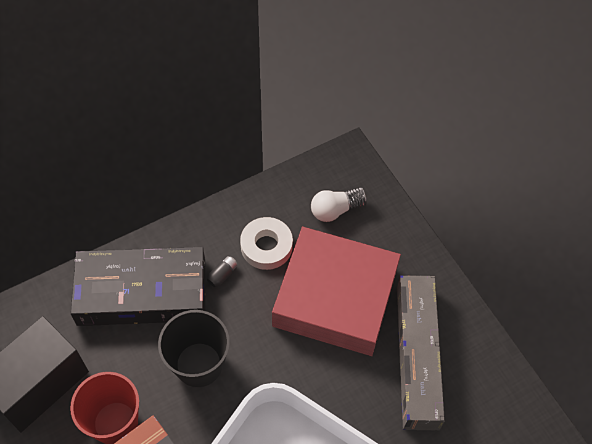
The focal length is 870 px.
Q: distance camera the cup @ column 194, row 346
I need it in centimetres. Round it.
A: 110
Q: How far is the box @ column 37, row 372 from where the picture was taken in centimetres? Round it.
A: 101
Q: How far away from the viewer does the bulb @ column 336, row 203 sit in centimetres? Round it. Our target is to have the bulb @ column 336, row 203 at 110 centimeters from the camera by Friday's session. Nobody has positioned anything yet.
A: 117
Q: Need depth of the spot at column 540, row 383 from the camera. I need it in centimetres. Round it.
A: 109
